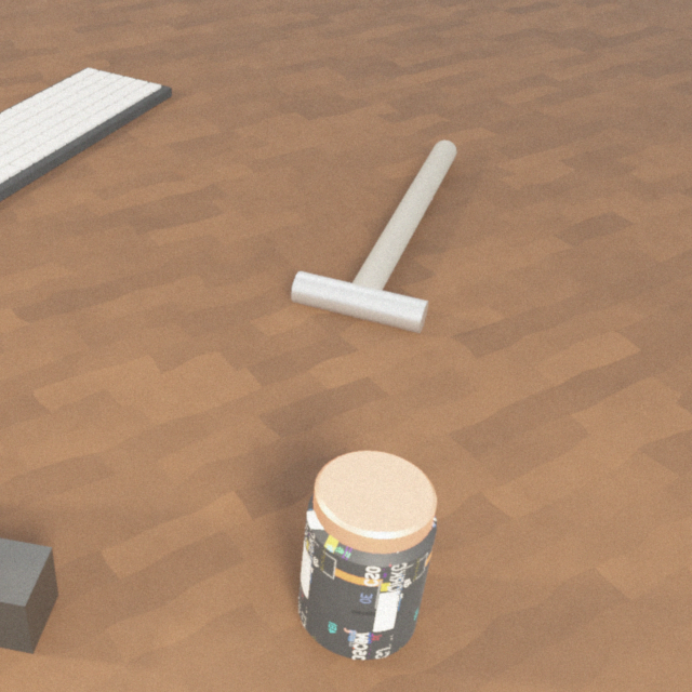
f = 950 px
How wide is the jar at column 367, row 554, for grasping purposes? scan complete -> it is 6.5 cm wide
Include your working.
True span = 6.5 cm (given)
So the width is 6.5 cm.
